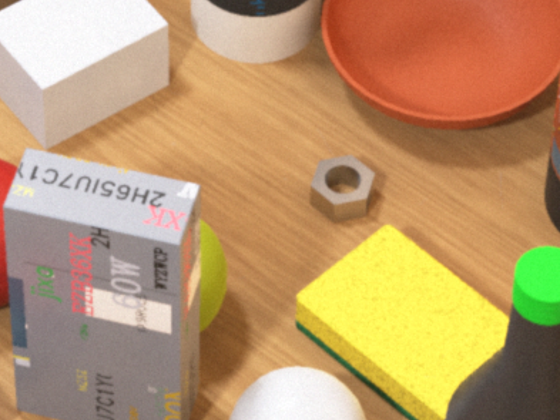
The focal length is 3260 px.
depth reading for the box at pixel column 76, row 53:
1.8 meters.
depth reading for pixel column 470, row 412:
1.5 meters.
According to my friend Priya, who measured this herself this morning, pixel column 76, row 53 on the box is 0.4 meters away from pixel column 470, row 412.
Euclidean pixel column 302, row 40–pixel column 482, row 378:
0.4 meters.
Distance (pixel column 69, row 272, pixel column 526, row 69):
0.3 meters.
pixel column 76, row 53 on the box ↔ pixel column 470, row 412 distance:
0.4 meters.
